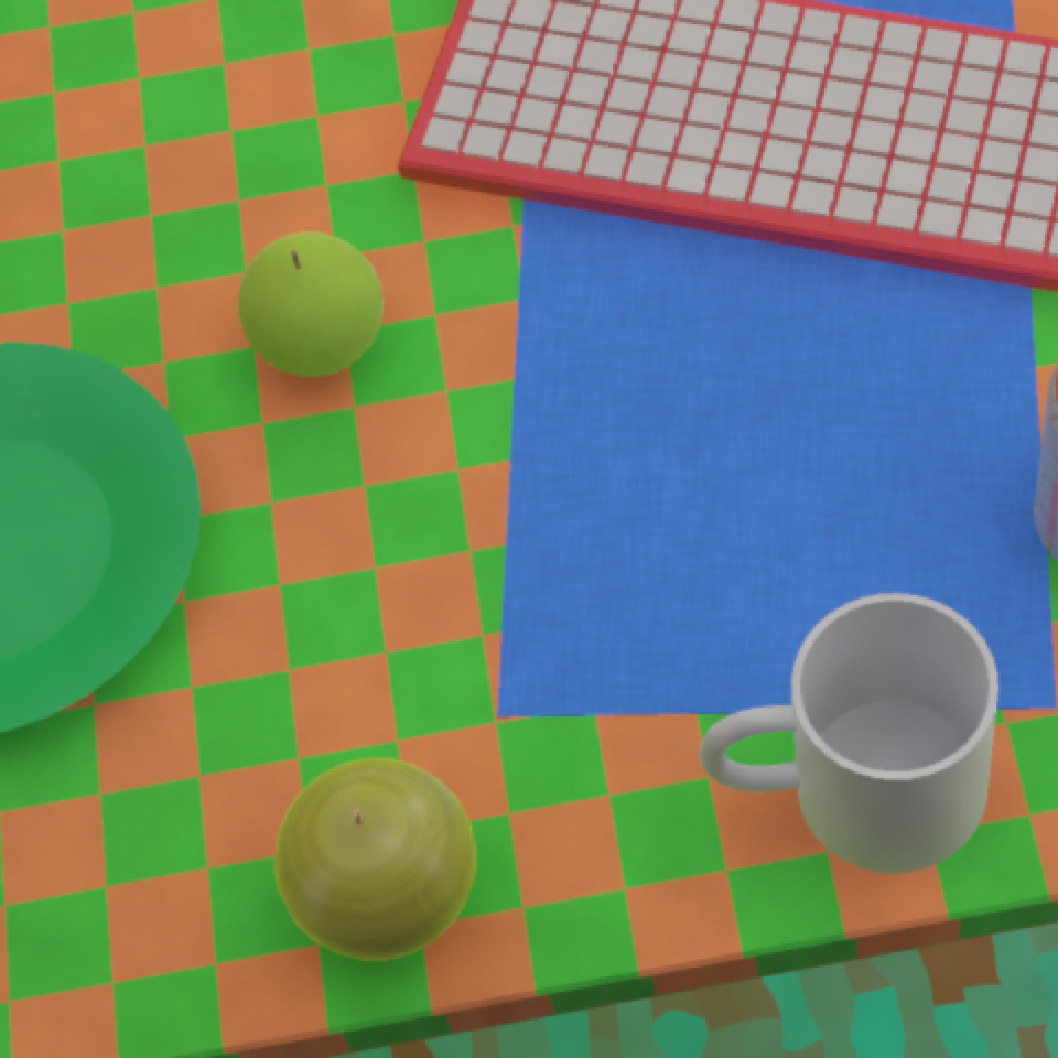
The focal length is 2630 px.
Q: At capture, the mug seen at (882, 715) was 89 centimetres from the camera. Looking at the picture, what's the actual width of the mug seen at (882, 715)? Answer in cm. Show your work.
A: Depth = 89.0 cm (as stated)
Edges: (794, 671), (985, 789)
Span in the image = sqrt((985 - 794)**2 + (789 - 671)**2) = 225 px
Physical span = depth * span in the image / focal length = 89.0 * 225 / 2630 = 7.6 cm
